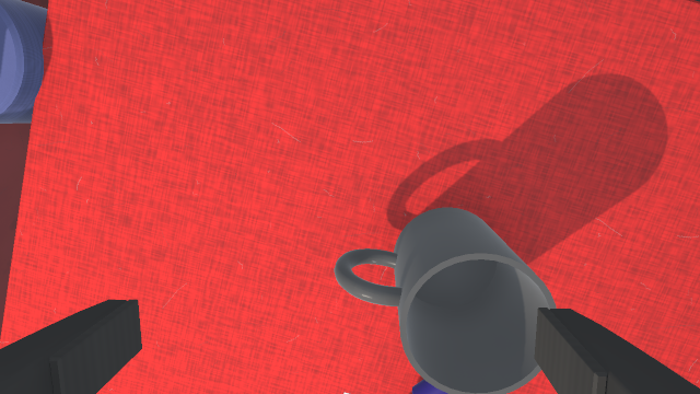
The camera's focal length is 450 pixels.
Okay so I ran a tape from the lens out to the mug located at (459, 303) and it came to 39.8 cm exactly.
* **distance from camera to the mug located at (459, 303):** 39.8 cm
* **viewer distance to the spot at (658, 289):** 39 cm
